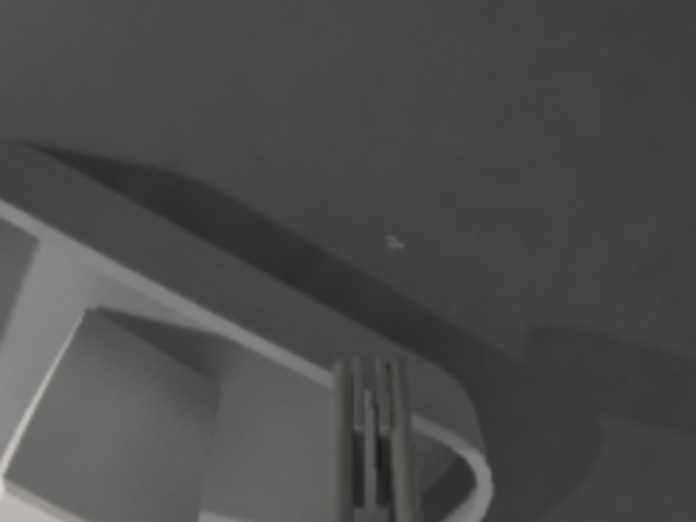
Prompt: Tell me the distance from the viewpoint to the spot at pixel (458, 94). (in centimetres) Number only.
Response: 13.4

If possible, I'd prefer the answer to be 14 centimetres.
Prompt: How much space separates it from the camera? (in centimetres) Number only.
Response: 13.4

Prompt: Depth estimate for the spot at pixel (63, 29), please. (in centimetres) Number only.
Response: 12.4

